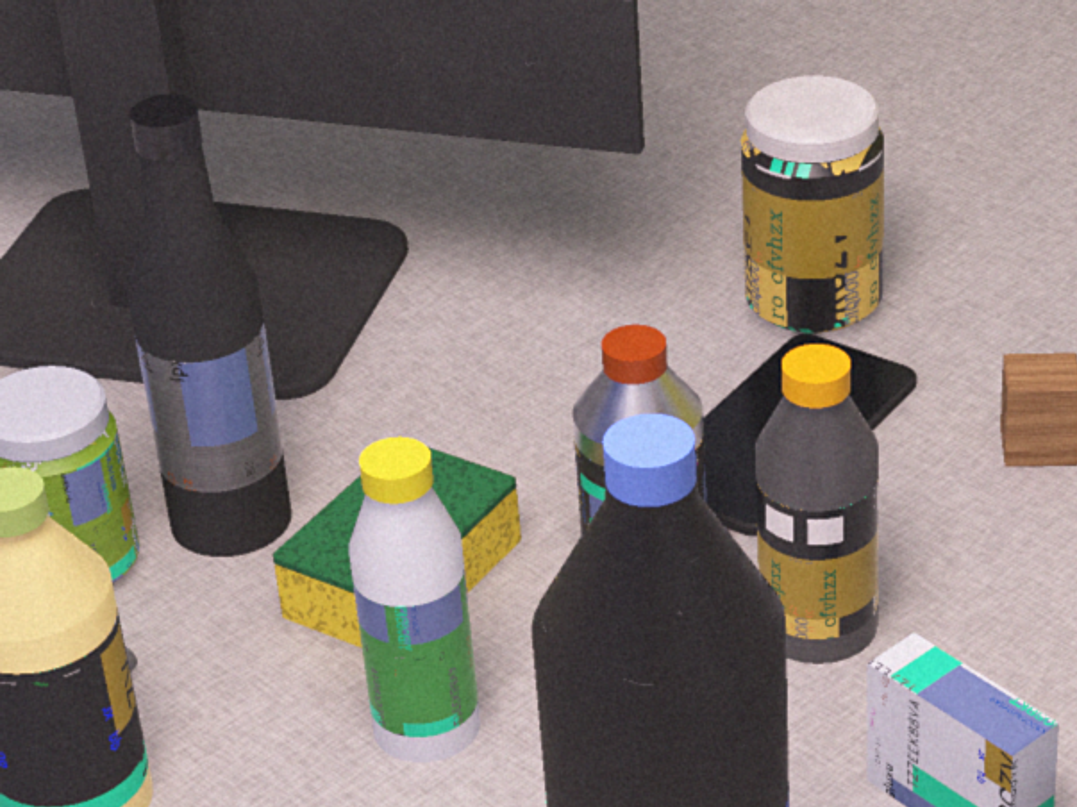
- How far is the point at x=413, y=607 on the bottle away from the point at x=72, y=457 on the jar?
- 0.21 m
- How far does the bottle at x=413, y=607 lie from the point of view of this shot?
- 1.24 m
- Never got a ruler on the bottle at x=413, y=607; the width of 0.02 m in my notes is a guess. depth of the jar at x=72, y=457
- 1.34 m
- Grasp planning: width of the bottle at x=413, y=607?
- 0.05 m
